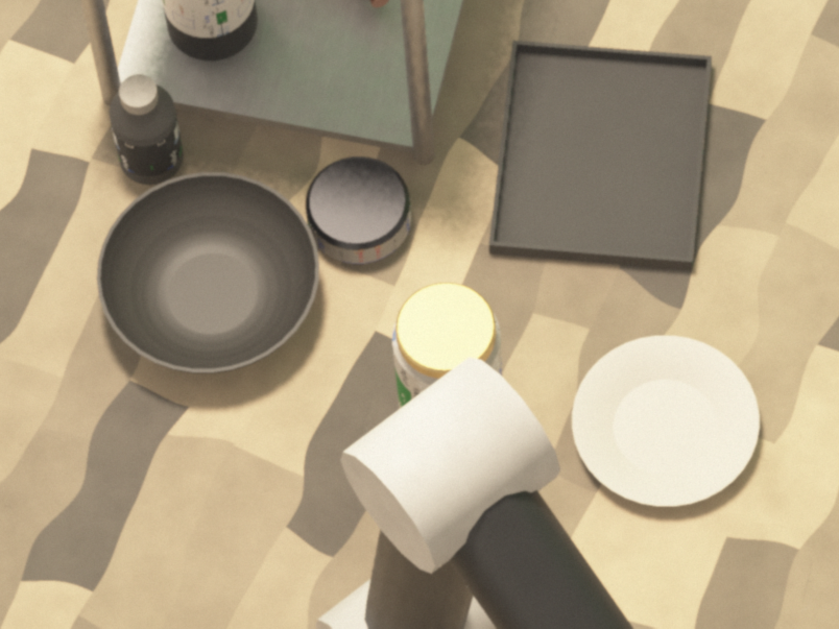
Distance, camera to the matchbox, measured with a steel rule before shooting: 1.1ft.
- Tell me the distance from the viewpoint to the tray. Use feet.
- 11.5ft.
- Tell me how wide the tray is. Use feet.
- 0.5ft.
